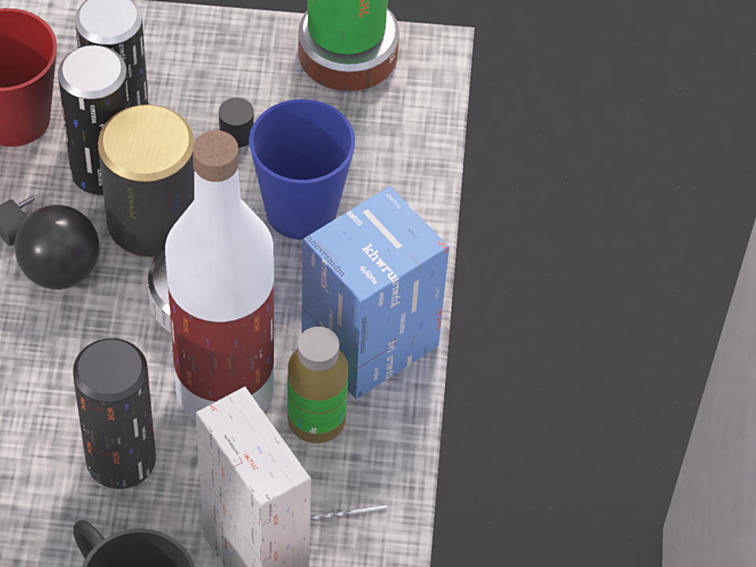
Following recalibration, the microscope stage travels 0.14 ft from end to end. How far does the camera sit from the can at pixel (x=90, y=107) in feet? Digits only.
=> 6
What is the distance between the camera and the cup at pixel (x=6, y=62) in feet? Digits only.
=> 6
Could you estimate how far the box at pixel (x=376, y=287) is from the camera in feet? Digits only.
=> 5
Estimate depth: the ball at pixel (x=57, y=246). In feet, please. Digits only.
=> 6
